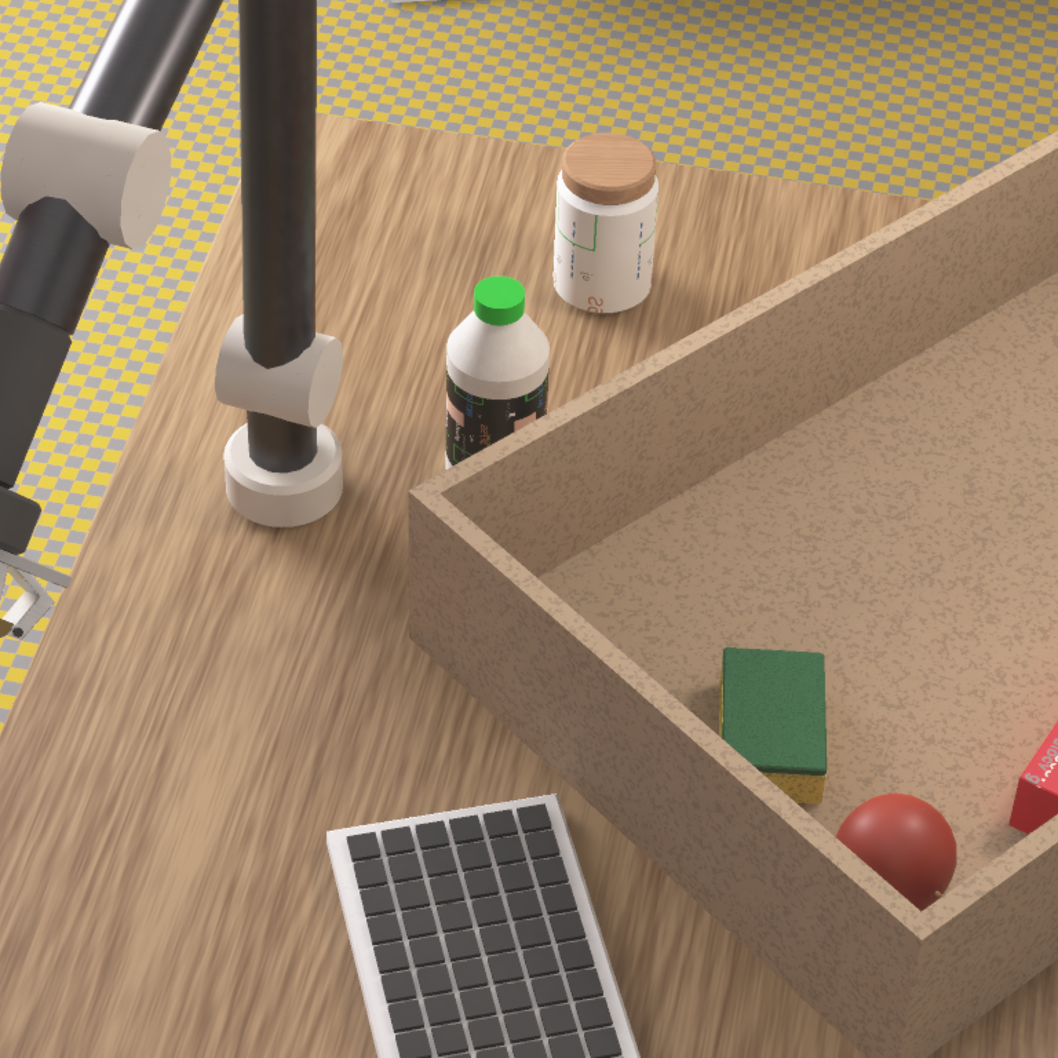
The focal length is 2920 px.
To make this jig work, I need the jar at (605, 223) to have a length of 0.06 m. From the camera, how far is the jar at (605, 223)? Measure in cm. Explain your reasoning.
Physical size ≈ 11.8 cm
Edges: (602, 313), (609, 133)
Apparent size = √((609 − 602)² + (313 − 133)²) = 180 px
Distance = focal length × physical size / apparent size = 2920 × 11.8 / 180 = 191.4 cm
